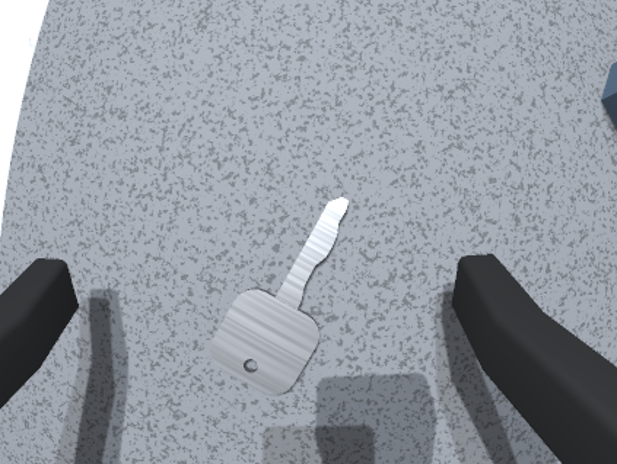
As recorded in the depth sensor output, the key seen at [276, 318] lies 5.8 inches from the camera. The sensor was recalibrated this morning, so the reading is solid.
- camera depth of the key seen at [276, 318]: 5.8 inches.
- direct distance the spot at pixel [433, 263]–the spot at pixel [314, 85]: 2.8 inches.
